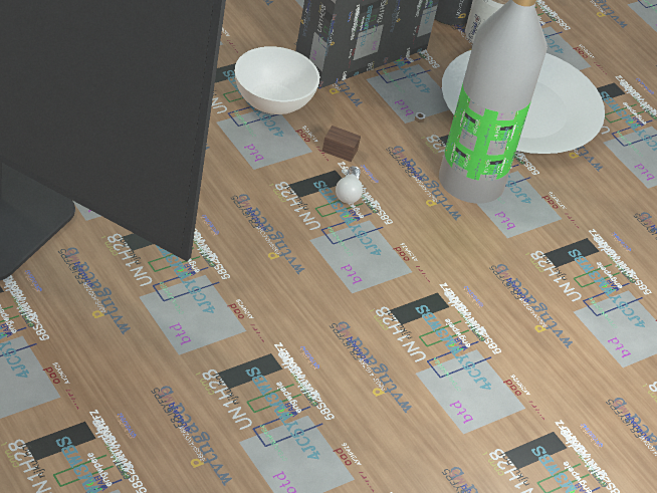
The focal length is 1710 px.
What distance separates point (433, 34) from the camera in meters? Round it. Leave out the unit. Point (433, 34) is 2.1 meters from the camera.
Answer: 2.1
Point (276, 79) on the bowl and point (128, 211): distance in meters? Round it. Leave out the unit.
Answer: 0.4
